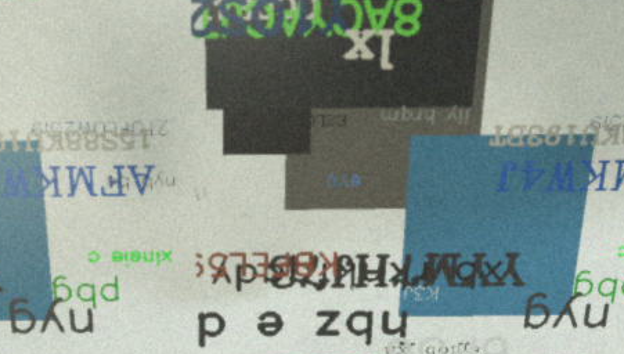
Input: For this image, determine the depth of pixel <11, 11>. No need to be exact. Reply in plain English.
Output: The depth is 0.16 m.
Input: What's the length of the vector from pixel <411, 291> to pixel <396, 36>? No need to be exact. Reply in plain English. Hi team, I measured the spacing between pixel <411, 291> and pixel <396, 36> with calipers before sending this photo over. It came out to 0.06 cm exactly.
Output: I think there's been a mix-up: it looks like 0.06 m, not 0.06 cm.
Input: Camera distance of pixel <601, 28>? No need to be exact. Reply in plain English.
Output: Somewhere near 0.18 m.
